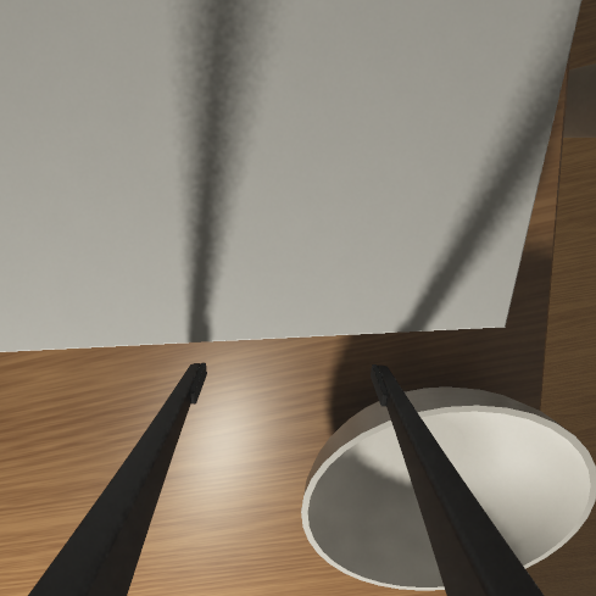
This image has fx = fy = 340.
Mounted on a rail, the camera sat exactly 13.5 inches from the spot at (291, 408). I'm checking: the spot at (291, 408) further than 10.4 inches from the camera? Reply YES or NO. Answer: YES
